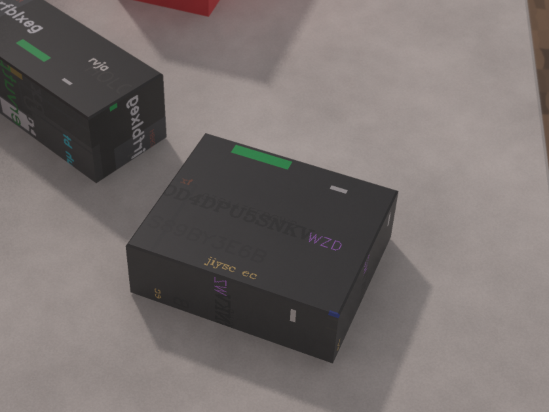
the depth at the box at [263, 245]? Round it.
0.38 metres
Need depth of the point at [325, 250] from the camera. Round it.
0.38 metres
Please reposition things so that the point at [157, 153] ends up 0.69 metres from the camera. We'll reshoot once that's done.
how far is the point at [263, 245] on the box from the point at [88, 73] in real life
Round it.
0.12 metres
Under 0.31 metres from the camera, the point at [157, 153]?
No
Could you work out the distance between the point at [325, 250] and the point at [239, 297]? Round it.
0.04 metres
